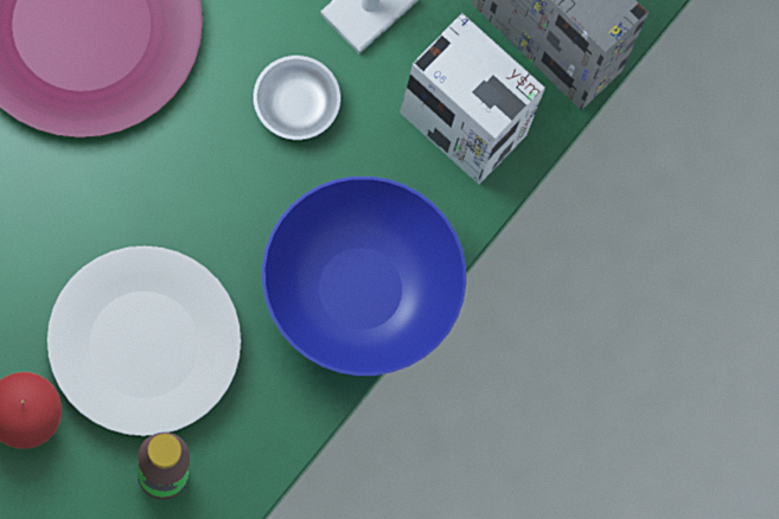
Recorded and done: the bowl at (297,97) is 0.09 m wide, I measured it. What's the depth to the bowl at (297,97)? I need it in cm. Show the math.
Real span ~ 9.0 cm (your figure)
Edge pixels: (254, 97), (339, 97)
Span in the image = 339 - 254 = 85 px
Focal length ~ 3940 px
Distance = focal length * real span / span in the image = 3940 * 9.0 / 85 = 417.2 cm
